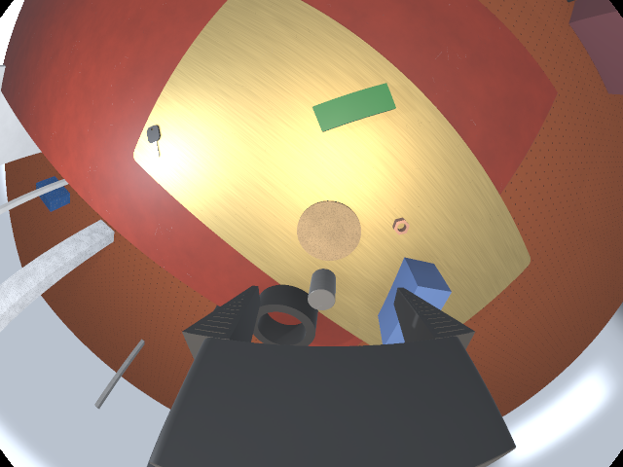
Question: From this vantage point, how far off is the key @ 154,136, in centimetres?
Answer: 28 centimetres

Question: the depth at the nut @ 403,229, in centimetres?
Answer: 29.9 centimetres

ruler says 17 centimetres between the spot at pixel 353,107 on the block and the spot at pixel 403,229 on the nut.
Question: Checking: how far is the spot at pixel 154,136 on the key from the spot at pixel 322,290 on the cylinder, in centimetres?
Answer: 33.9 centimetres

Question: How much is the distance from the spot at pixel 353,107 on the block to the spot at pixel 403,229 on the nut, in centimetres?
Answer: 17 centimetres

